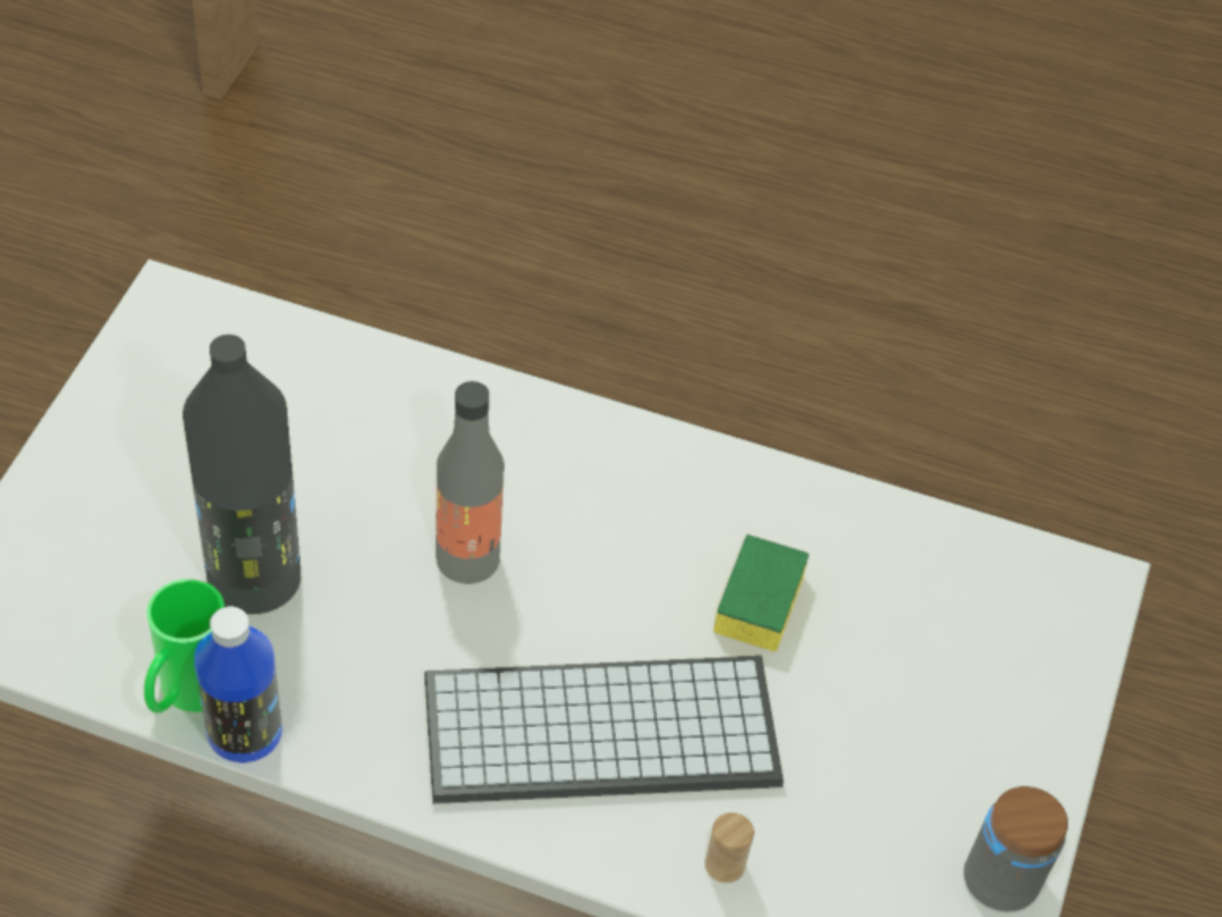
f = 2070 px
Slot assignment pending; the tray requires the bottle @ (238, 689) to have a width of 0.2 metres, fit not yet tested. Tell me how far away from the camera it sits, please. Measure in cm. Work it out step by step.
Actual span ≈ 6.4 cm
Opposite edges: (199, 689), (276, 681)
Apparent span = √((276 - 199)² + (689 - 681)²) = 77 px
Distance from the camera = focal length · actual span / apparent span = 2070 · 6.4 / 77 = 172.1 cm
